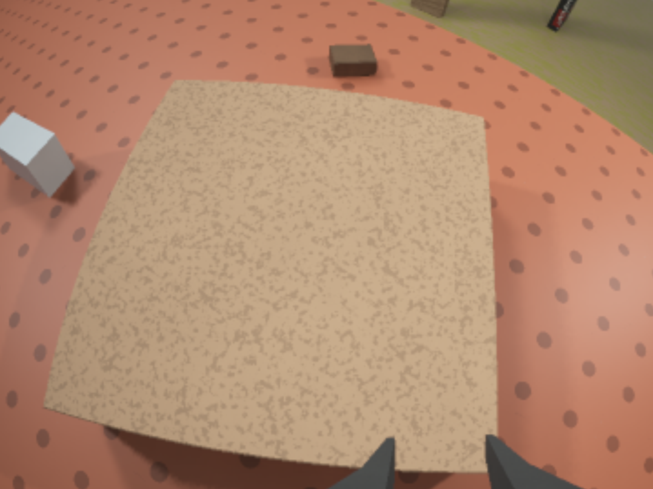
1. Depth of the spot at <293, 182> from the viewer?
~23.5 centimeters
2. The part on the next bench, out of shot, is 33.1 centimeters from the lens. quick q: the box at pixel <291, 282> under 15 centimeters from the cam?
No
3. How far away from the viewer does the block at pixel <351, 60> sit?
~37.2 centimeters
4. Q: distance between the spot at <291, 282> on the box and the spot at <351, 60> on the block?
~26.2 centimeters
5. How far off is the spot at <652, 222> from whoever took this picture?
~31.6 centimeters
